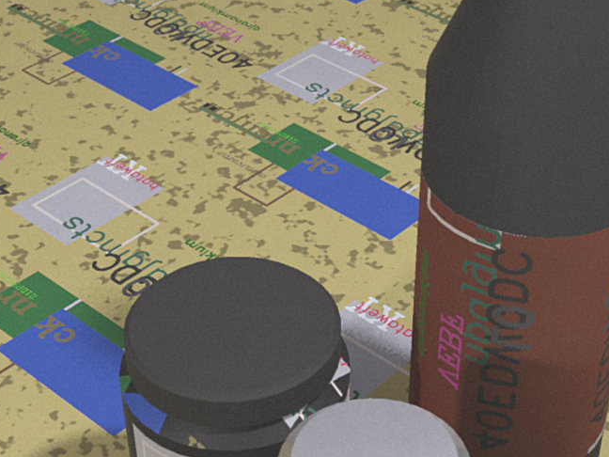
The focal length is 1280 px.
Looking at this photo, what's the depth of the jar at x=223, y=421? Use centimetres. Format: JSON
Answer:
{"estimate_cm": 39.7}
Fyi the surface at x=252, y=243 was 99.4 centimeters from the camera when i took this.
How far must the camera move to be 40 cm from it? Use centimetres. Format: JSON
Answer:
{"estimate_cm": 59.4}
